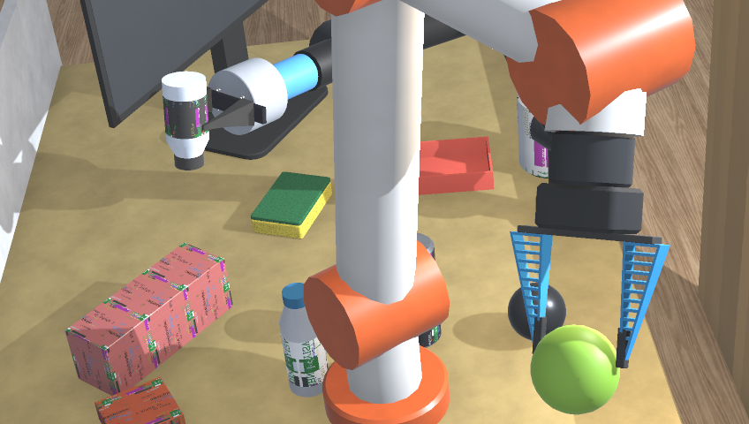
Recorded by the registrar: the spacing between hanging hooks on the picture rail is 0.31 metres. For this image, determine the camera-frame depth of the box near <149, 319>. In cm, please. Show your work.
Actual size ≈ 21.3 cm
Edge pixels: (77, 374), (224, 265)
Apparent size = √((224 - 77)² + (374 - 265)²) = 183 px
Focal length ≈ 1380 px
Depth = focal length × actual size / apparent size = 1380 × 21.3 / 183 = 160.6 cm
